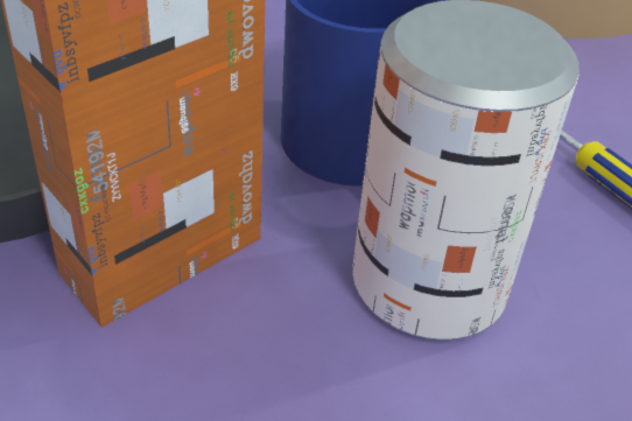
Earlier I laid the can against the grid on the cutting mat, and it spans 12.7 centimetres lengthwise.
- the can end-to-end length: 12.7 centimetres
